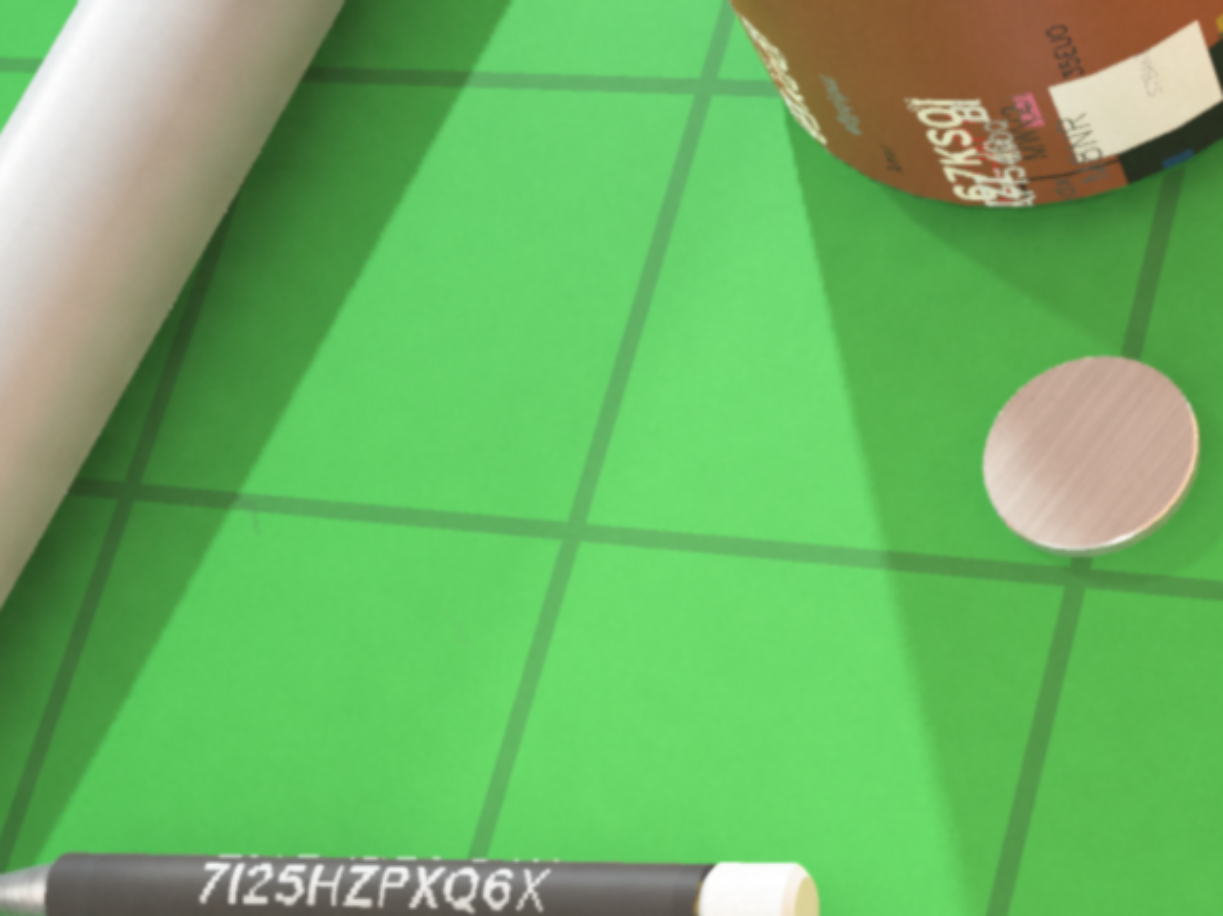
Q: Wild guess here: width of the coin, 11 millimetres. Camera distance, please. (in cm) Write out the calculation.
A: Physical span ≈ 2.1 cm
Edge pixels: (984, 456), (1198, 456)
Span in pixels = 1198 - 984 = 214 px
Focal length ≈ 3300 px
Distance = focal length × physical span / span in pixels = 3300 × 2.1 / 214 = 32.4 cm
